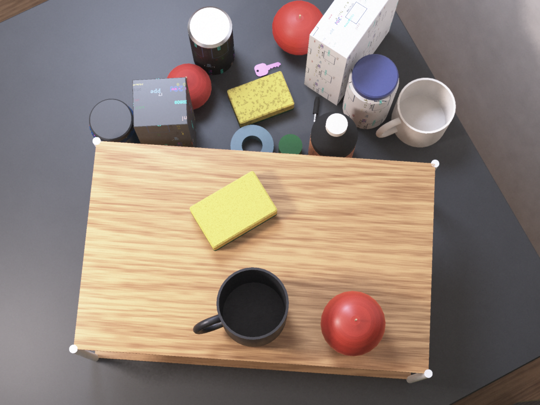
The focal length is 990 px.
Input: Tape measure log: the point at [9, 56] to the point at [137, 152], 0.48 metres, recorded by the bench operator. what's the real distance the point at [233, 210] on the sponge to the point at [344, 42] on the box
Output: It comes to 0.38 metres.
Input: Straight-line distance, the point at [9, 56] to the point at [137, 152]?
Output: Straight line: 0.48 metres.
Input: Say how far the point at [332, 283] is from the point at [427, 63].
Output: I get 1.35 metres.
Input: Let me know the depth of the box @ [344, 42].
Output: 1.85 metres.
